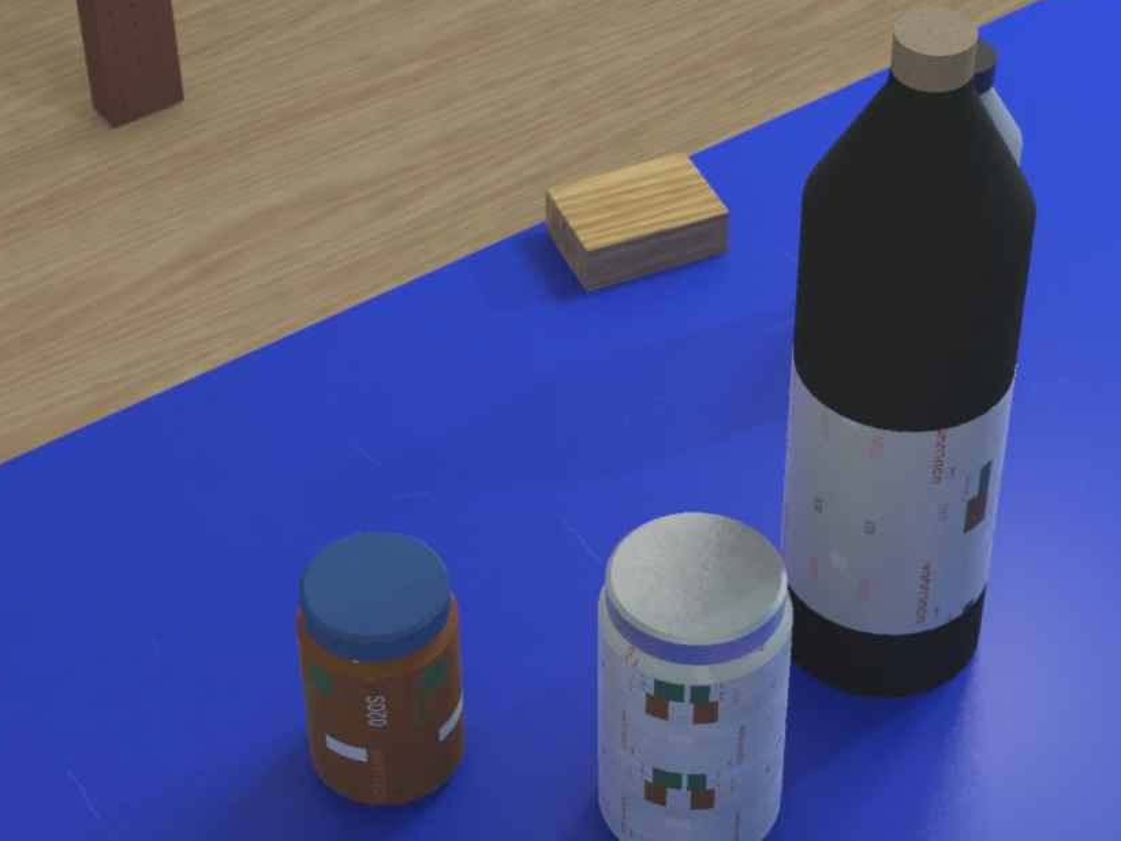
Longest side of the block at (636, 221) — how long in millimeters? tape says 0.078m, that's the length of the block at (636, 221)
78 mm
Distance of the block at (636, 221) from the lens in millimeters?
~1240 mm
